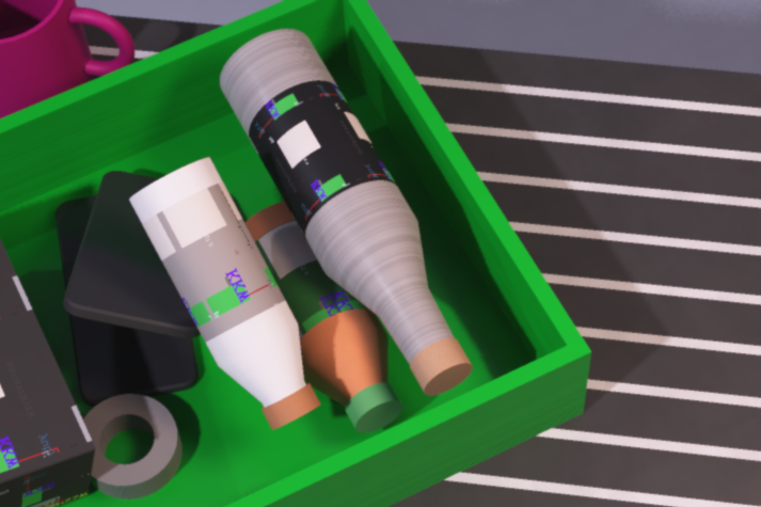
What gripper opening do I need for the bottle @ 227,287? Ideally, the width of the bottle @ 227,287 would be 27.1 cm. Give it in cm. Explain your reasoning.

Distance from the camera ~ 94.6 cm
Edges: (192, 318), (271, 275)
Apparent size = sqrt((271 - 192)**2 + (318 - 275)**2) = 90 px
Focal length ~ 1760 px
True size = distance from the camera * apparent size / focal length = 94.6 * 90 / 1760 = 4.8 cm
